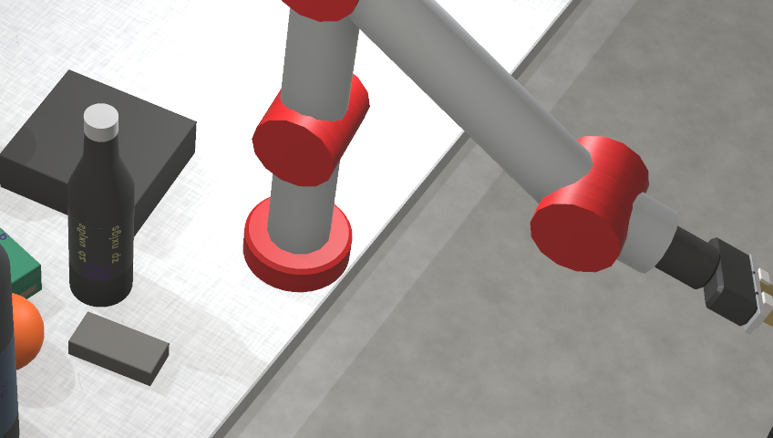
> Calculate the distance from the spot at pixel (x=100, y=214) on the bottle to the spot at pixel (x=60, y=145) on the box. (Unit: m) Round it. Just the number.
0.2
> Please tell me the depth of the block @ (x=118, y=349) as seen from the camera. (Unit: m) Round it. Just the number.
1.8
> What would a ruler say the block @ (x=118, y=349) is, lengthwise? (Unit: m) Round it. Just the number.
0.1
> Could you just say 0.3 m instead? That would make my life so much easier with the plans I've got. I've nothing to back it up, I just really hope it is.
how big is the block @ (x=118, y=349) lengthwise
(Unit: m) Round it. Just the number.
0.1
